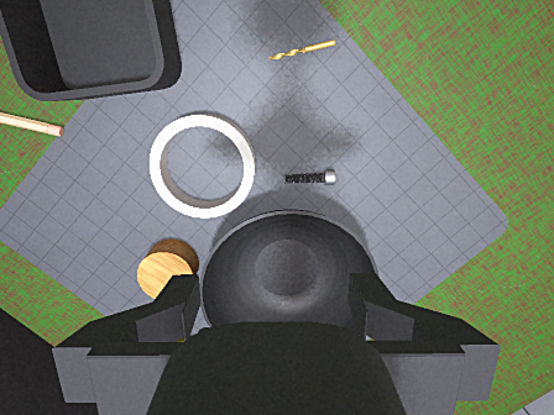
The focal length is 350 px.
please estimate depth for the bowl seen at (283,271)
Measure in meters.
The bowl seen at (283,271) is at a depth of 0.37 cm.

0.37 cm can't be right. It looks like about 0.37 m.

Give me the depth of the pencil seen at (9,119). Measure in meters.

0.31 m.

